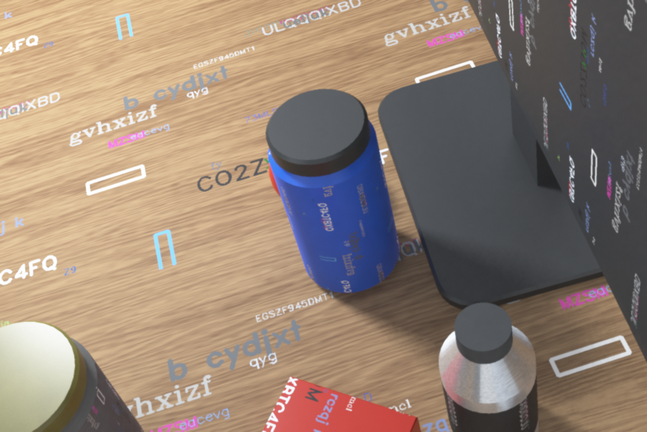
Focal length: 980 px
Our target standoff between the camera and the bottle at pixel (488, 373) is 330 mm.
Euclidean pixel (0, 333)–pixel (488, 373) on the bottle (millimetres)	278
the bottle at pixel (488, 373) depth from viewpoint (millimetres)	518
